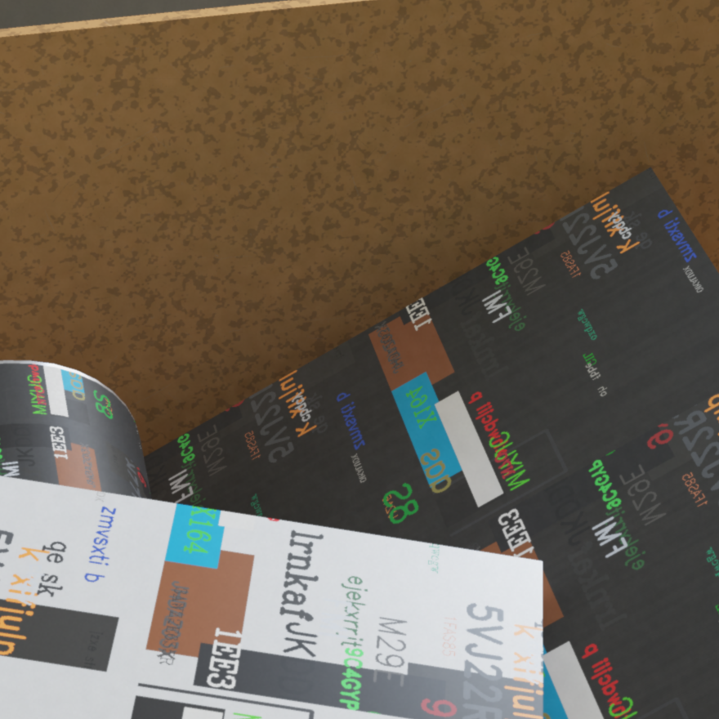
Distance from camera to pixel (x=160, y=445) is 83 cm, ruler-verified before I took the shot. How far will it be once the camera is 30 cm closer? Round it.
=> 53 cm
